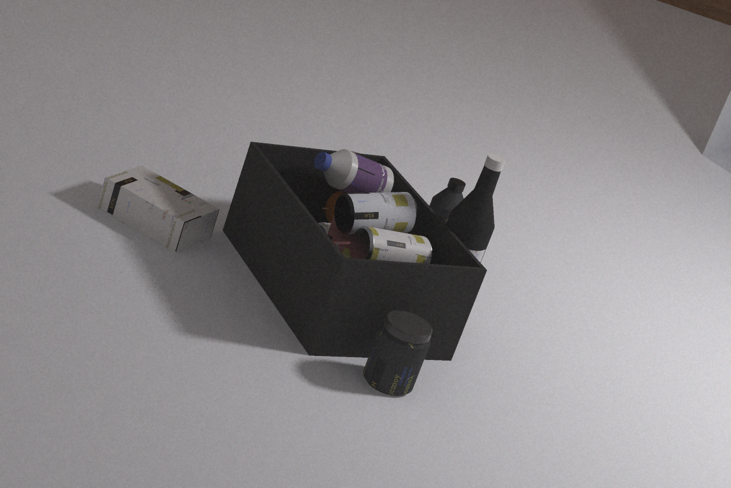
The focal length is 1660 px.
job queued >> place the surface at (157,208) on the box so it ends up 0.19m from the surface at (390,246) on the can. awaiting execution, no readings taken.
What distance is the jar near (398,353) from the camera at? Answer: I'd say 2.46m.
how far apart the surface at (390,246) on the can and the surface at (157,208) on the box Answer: About 0.38m apart.
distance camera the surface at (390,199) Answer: Approximately 2.68m.
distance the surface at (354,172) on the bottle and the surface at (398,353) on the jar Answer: About 0.4m apart.
